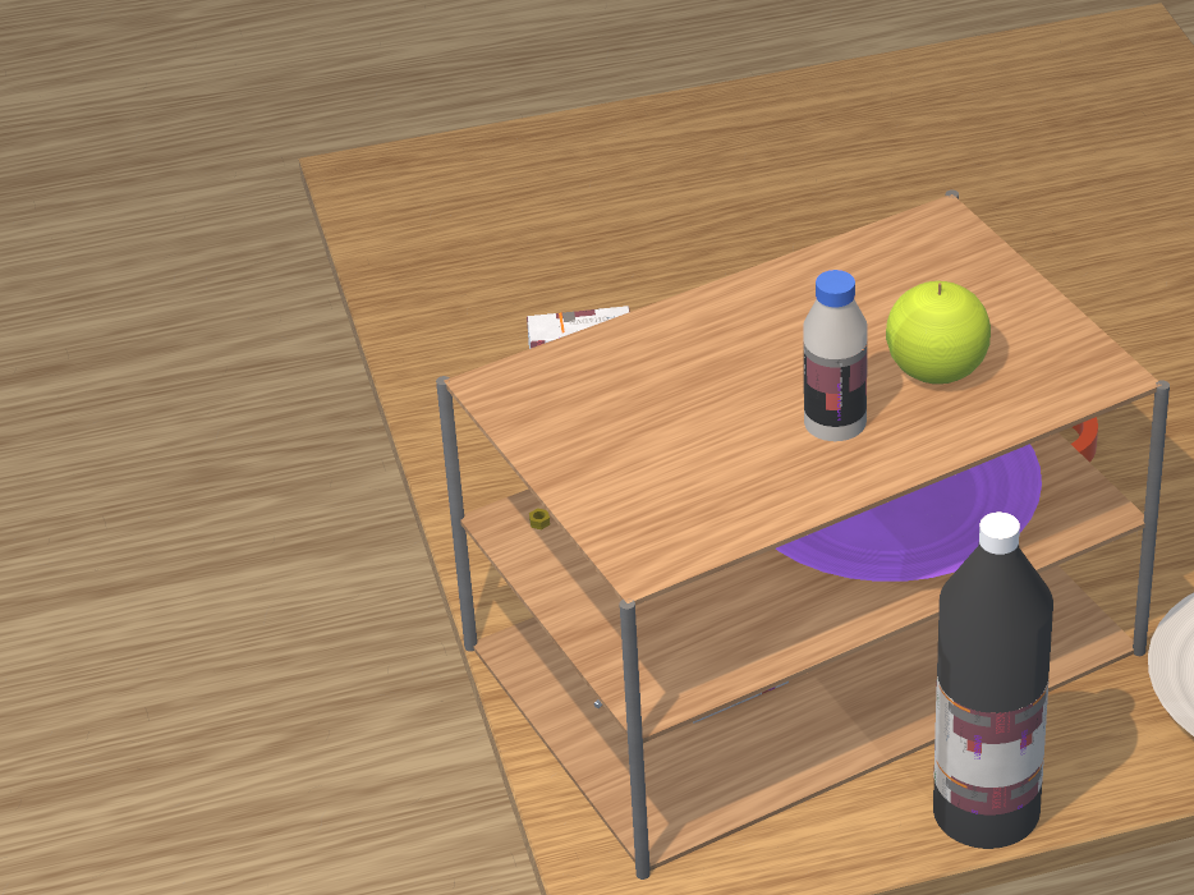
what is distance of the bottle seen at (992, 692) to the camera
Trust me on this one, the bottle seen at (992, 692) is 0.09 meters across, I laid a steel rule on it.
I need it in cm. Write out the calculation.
True size ≈ 9.0 cm, as given
Edge pixels: (938, 679), (1047, 682)
Size in the image = √((1047 - 938)² + (682 - 679)²) = 109 px
Focal length ≈ 3120 px
Depth = focal length · true size / size in the image = 3120 · 9.0 / 109 = 257.6 cm
